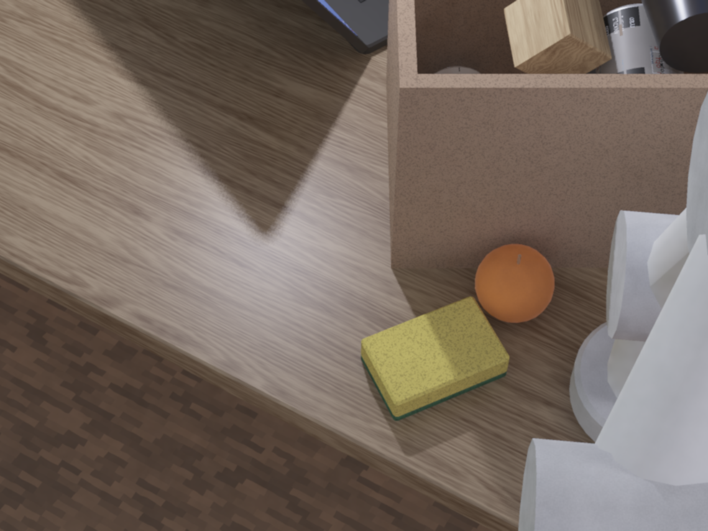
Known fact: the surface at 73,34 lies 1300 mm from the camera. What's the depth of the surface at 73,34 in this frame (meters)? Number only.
1.3
